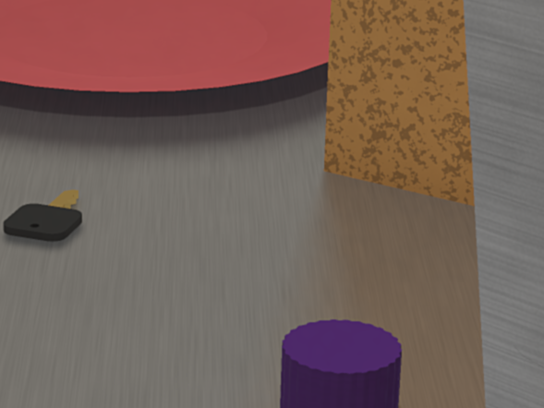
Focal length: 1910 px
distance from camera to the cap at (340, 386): 622 mm.
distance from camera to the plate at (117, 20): 1055 mm.
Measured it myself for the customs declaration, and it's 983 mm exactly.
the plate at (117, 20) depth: 983 mm.
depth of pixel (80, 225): 745 mm.
